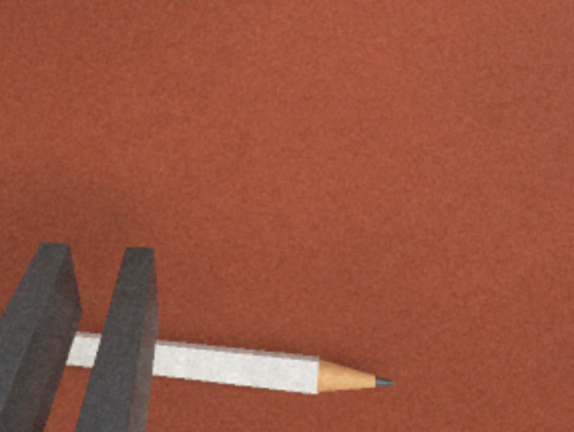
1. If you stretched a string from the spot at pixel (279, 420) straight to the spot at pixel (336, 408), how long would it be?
2cm.
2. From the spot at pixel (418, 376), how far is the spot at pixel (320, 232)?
5.7cm.
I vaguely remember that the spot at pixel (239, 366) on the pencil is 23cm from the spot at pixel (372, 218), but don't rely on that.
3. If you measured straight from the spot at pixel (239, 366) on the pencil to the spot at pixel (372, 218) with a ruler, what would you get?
6.1cm.
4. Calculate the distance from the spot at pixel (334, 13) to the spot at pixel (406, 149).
3.7cm.
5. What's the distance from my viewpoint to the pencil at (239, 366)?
16.1cm.
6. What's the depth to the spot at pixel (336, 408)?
17.8cm.
